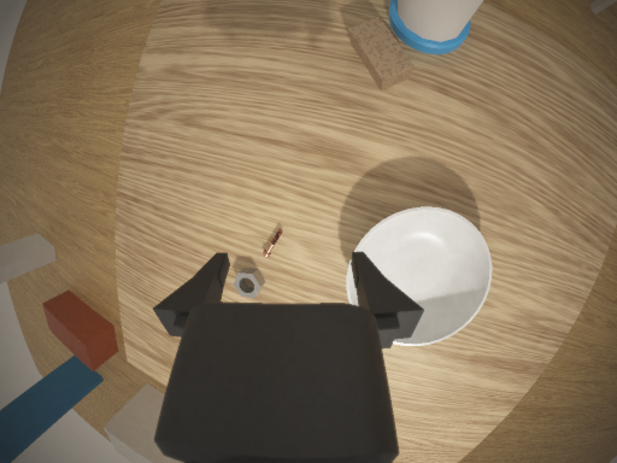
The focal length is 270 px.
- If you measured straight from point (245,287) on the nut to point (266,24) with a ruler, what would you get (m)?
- About 0.324 m
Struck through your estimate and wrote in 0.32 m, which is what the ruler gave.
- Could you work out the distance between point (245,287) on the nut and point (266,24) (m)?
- 0.32 m
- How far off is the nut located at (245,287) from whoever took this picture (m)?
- About 0.327 m
